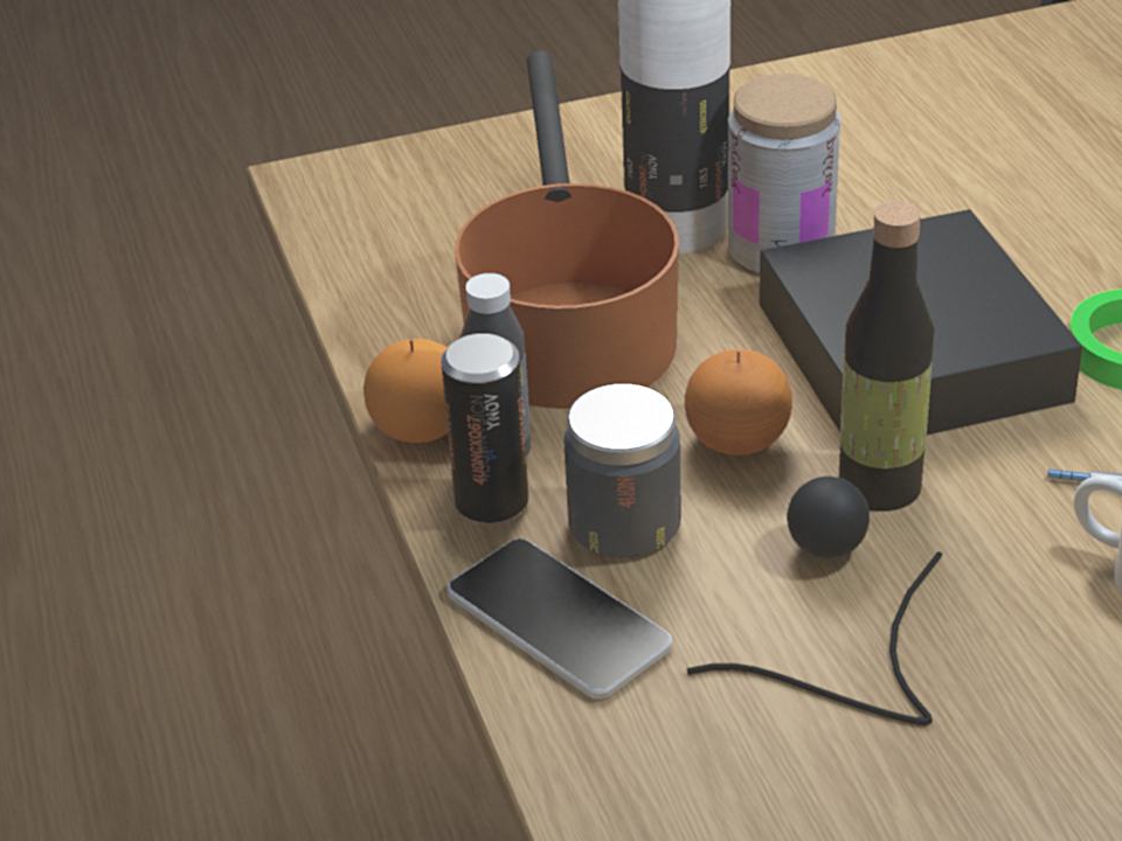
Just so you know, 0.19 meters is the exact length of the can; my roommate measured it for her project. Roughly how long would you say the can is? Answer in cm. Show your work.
True size = 19.0 cm, as given
Answer: 19.0 cm
